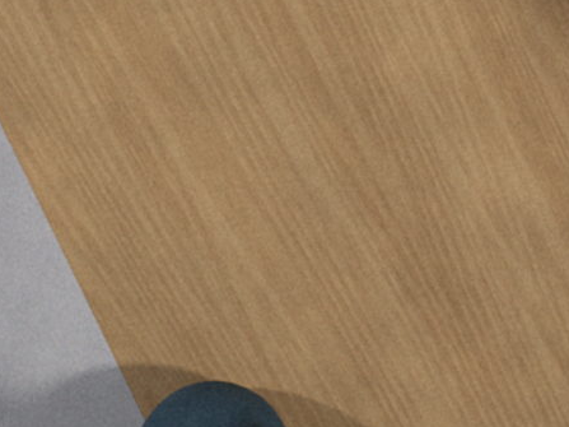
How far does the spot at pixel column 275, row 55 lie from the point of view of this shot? Roughly 22.3 centimetres
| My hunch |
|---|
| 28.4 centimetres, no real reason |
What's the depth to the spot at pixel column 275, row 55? Roughly 22.3 centimetres
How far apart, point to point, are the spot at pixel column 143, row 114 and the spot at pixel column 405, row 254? Roughly 10.8 centimetres
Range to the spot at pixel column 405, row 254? Roughly 24.2 centimetres
